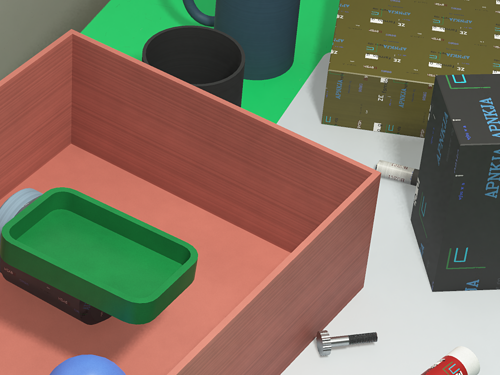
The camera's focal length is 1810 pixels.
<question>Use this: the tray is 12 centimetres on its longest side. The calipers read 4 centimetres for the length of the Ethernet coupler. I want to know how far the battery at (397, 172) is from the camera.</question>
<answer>About 137 centimetres.</answer>
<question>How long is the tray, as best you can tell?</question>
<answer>12 centimetres.</answer>
